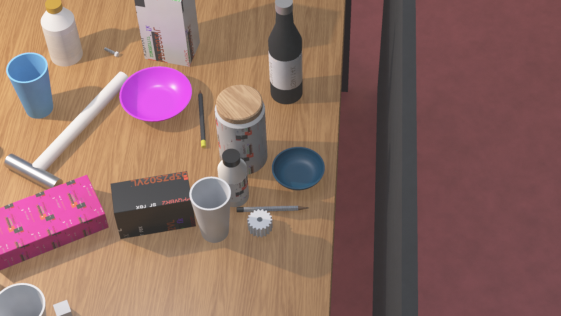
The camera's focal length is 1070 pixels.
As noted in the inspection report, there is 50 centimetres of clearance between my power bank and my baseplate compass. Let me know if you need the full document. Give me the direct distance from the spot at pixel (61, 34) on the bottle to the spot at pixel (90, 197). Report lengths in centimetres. 35 centimeters
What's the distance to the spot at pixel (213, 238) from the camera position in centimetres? 177 centimeters
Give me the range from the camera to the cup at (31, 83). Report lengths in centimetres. 187 centimeters
